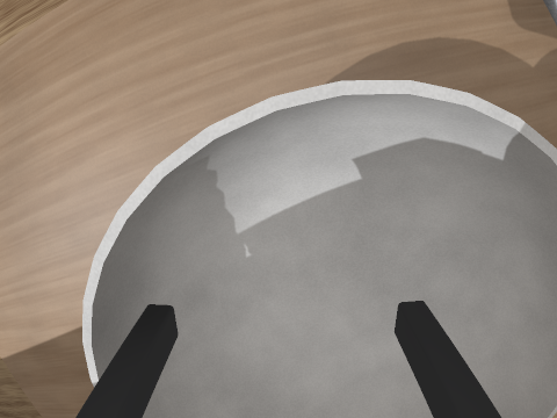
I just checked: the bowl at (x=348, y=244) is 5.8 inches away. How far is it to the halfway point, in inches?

2.9 inches

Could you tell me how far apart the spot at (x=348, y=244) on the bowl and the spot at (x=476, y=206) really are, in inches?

Roughly 2.1 inches

